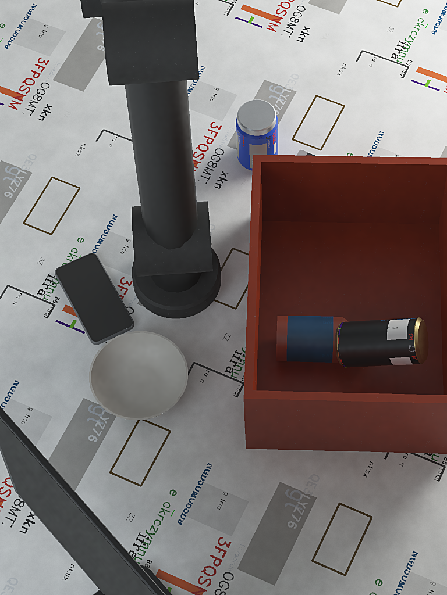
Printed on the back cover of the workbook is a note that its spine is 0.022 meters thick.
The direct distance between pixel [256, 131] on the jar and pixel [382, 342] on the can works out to 0.4 meters.
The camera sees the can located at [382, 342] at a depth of 2.3 meters.
